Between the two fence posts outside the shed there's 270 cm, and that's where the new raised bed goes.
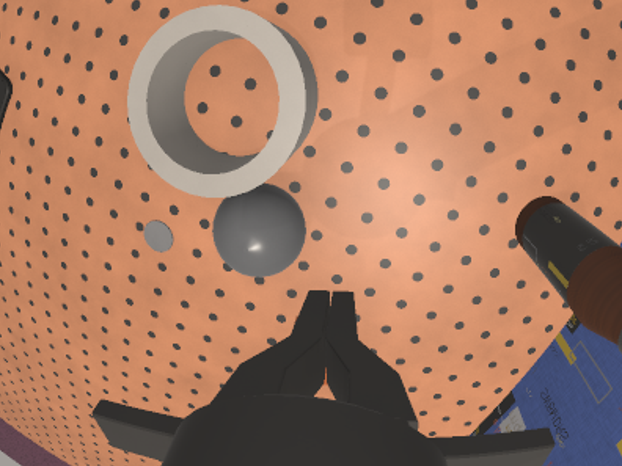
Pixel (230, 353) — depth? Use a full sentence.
The camera is separated from pixel (230, 353) by 31.2 cm.

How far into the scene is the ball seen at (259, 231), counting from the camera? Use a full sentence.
Seen from the camera, the ball seen at (259, 231) lies at a depth of 20.2 cm.

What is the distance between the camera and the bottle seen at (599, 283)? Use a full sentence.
The bottle seen at (599, 283) sits 13.7 cm from the camera.

